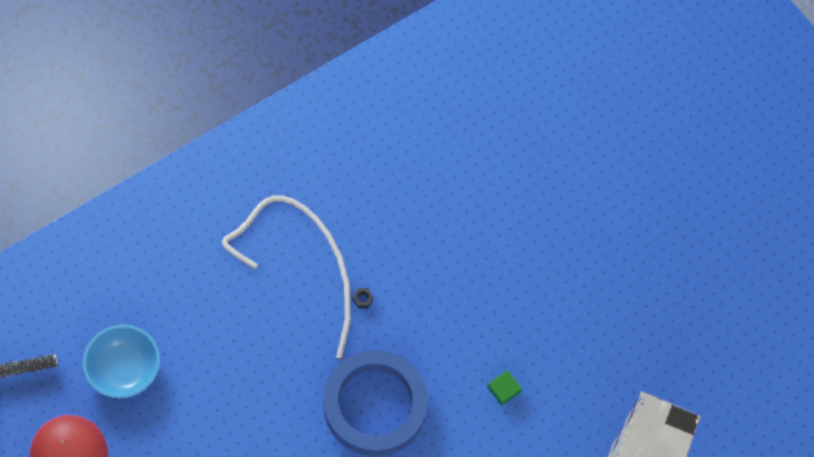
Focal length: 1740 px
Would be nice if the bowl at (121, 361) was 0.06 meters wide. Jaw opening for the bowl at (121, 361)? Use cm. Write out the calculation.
Distance from the camera ≈ 179.4 cm
Edge pixels: (84, 361), (158, 361)
Size in the image = 158 − 84 = 74 px
Actual size = distance from the camera × size in the image / focal length = 179.4 × 74 / 1740 = 7.6 cm
